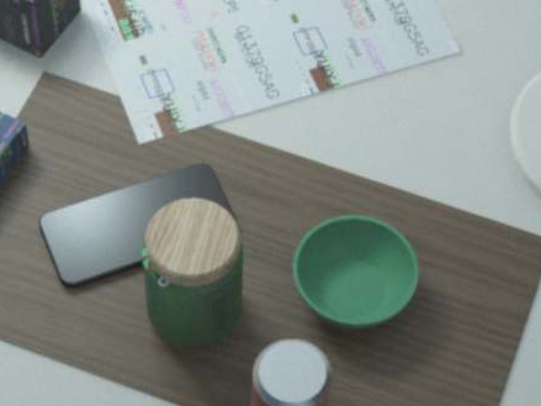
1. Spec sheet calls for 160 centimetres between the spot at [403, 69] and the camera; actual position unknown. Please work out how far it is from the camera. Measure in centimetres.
It's 137.1 cm away.
